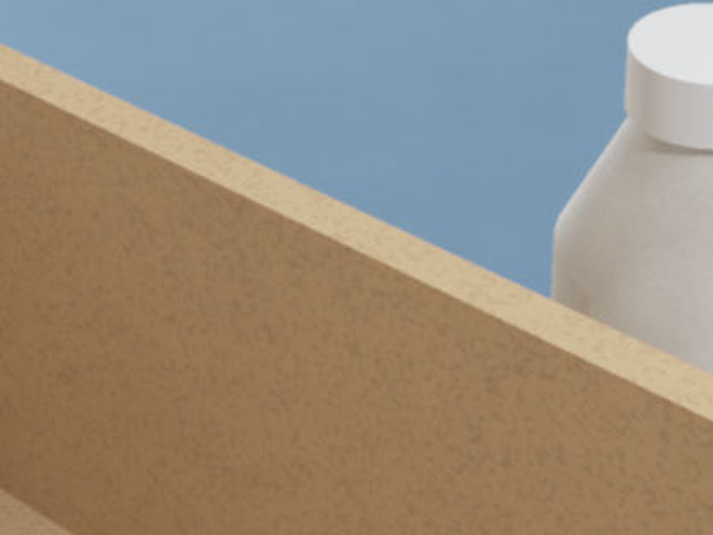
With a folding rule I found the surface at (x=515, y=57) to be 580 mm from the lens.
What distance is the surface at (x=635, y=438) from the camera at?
288 mm
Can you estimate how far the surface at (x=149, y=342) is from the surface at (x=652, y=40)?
104 mm
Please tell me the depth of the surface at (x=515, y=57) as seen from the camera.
580 mm
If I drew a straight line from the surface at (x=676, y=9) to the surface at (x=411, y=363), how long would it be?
75 mm
